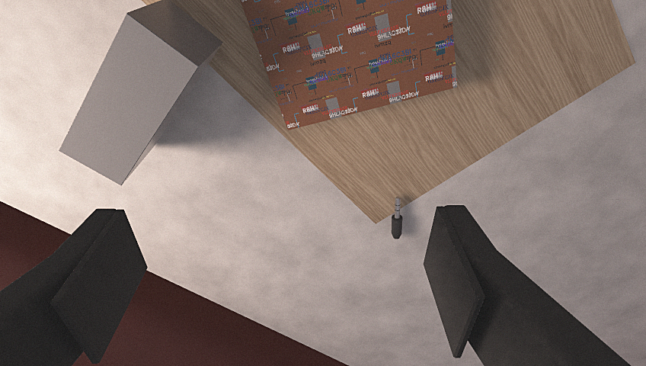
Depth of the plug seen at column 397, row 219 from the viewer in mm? ~428 mm
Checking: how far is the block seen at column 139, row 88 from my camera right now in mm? ~274 mm
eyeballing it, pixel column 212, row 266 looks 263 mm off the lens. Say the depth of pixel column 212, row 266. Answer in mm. ~494 mm
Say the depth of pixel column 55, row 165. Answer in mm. ~403 mm
